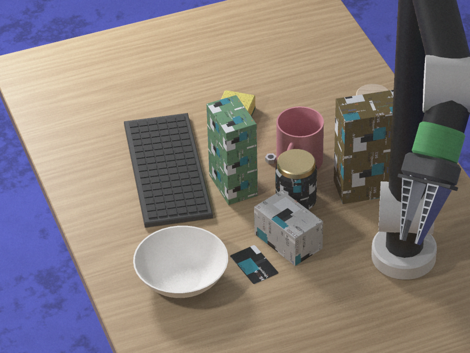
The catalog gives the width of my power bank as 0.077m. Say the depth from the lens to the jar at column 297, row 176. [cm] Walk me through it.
Real size ≈ 7.6 cm
Edges: (275, 178), (316, 179)
Apparent size = √((316 - 275)² + (179 - 178)²) = 41 px
Focal length ≈ 1710 px
Depth = focal length × real size / apparent size = 1710 × 7.6 / 41 = 317.0 cm
